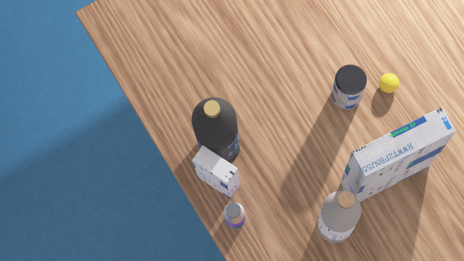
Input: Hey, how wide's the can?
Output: About 0.06 m.
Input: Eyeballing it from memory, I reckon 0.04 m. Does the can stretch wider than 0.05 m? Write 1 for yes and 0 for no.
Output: 1
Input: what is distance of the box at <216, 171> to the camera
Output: Approximately 1.92 m.
